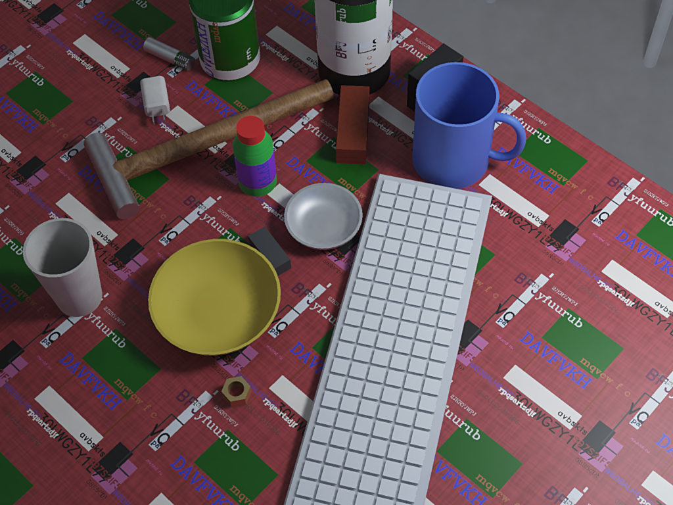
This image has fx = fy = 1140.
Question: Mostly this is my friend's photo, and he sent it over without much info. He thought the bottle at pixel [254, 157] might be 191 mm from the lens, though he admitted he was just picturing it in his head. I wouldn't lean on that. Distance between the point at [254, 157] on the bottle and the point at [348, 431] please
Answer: My estimate is 314 mm.

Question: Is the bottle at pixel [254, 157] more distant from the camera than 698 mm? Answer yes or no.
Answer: yes

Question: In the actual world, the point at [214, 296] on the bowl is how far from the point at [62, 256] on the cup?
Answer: They're about 165 mm apart.

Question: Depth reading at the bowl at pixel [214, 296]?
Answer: Roughly 1215 mm.

